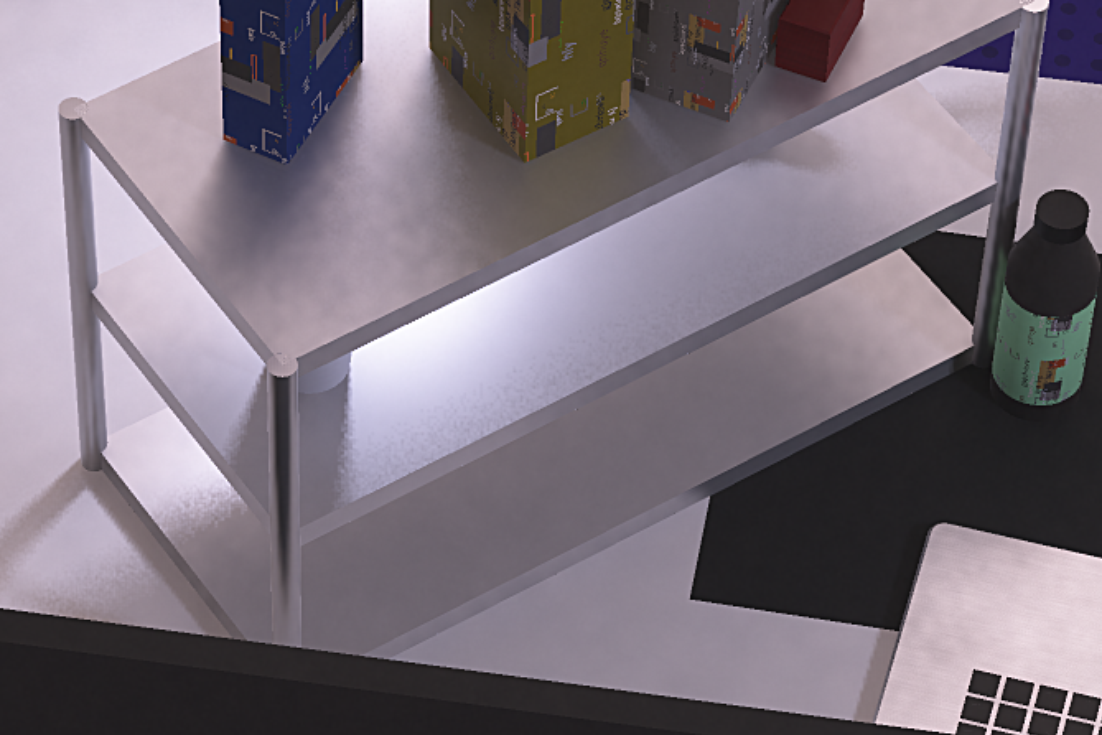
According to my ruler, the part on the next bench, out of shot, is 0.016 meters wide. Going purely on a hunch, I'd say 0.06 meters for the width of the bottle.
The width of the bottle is 0.05 meters.
